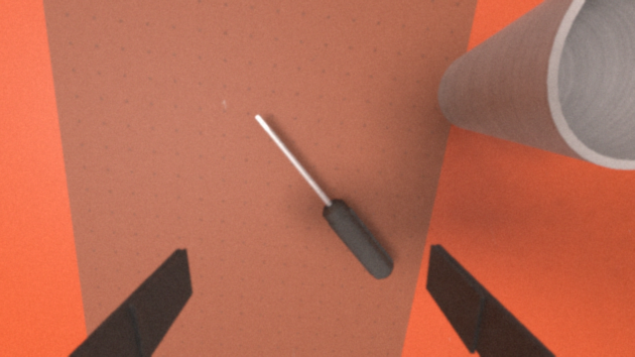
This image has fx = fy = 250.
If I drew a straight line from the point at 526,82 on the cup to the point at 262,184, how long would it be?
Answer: 13.9 cm
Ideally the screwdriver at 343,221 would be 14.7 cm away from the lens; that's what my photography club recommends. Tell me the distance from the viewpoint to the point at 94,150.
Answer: 15.8 cm
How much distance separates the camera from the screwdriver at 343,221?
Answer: 15.4 cm
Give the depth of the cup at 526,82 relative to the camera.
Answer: 8.2 cm
